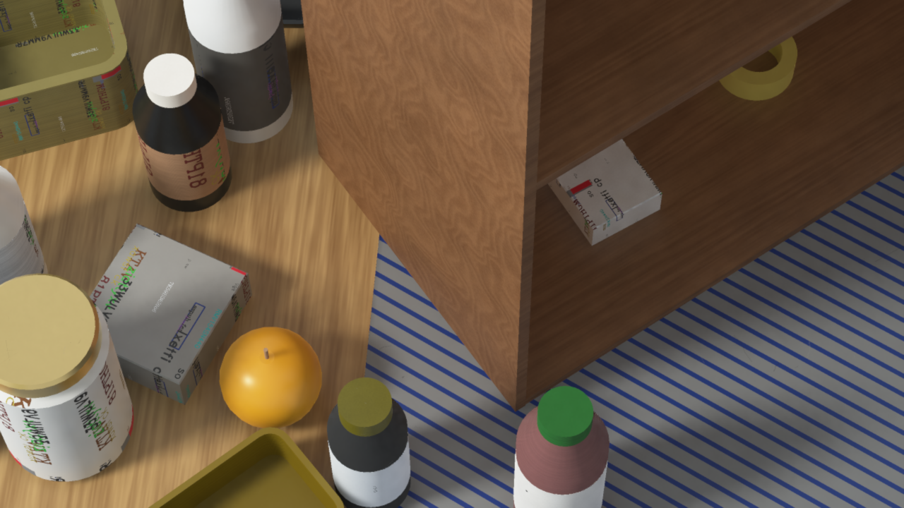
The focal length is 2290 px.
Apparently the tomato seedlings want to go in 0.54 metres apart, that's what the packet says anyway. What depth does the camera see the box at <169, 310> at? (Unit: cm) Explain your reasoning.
True size ≈ 8.3 cm
Endpoints: (104, 275), (220, 346)
Apparent size = sqrt((220 - 104)^2 + (346 - 275)^2) = 136 px
Depth = focal length * true size / apparent size = 2290 * 8.3 / 136 = 139.8 cm
